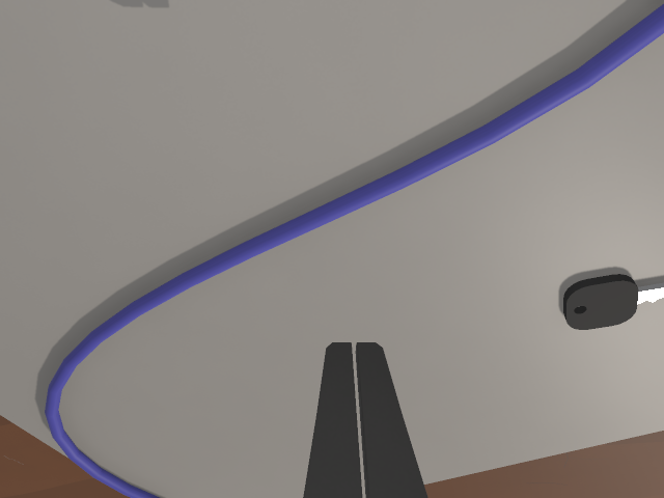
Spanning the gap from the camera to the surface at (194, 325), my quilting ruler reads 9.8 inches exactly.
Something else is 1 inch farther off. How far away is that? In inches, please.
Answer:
10.8 inches
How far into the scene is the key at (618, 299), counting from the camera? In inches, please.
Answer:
around 9.2 inches
